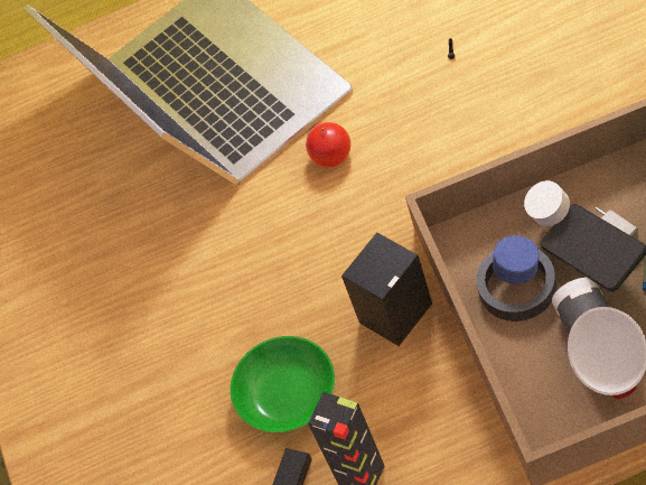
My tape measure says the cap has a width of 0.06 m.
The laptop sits 2.39 m from the camera.
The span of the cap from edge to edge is 0.06 m.
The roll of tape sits 2.08 m from the camera.
